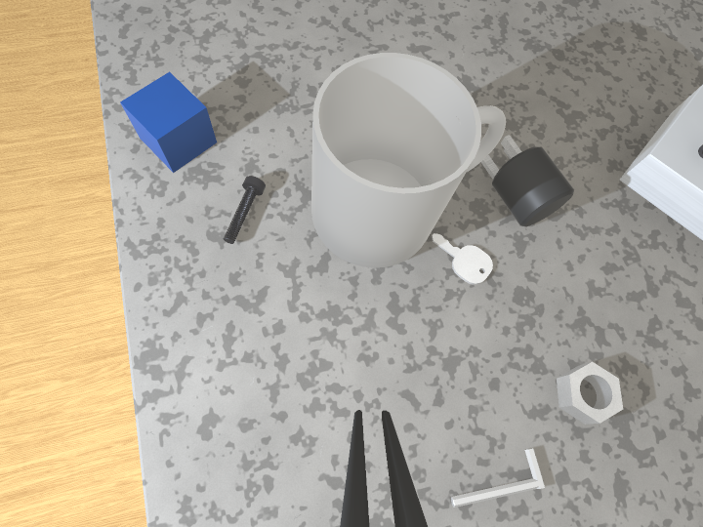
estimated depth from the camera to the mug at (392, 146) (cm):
33.3
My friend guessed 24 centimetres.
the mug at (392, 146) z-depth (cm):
33.3
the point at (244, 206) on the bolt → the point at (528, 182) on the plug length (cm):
19.3
